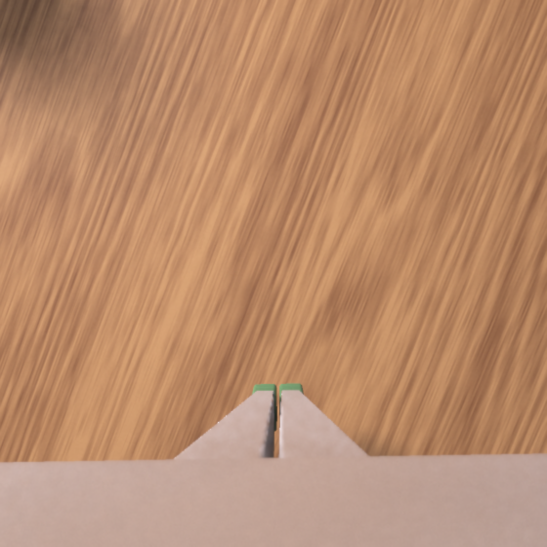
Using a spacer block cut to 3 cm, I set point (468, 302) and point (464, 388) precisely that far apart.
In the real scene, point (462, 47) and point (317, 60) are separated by 5 cm, point to point.
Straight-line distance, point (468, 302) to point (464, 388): 3 cm.
